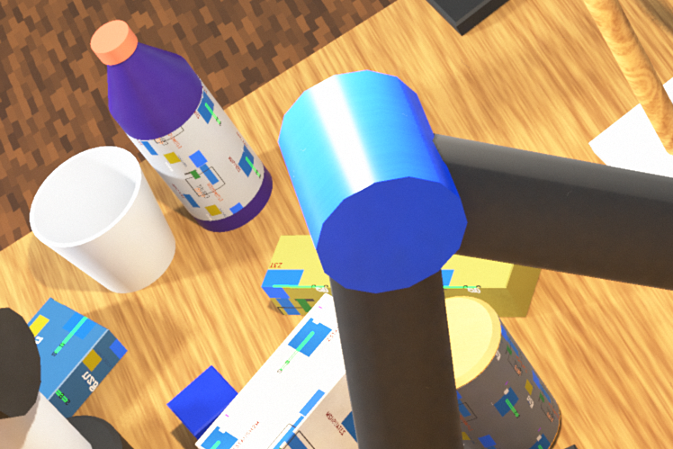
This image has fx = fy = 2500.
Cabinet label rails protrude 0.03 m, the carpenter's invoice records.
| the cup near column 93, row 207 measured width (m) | 0.08 |
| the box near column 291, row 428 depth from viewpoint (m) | 1.63 |
